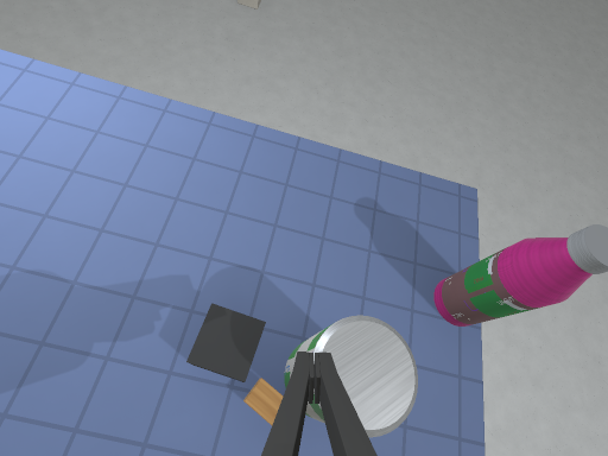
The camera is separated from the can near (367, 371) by 19.8 centimeters.
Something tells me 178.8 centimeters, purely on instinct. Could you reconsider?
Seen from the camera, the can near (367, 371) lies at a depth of 19.8 centimeters.
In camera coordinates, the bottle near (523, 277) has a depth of 25.1 centimeters.
